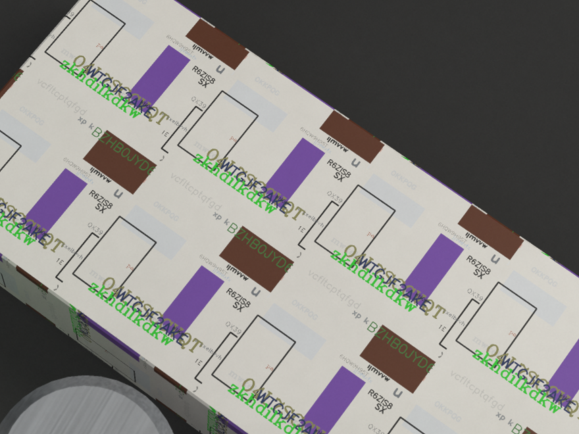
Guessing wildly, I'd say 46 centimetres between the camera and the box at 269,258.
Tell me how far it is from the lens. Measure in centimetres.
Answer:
62.8
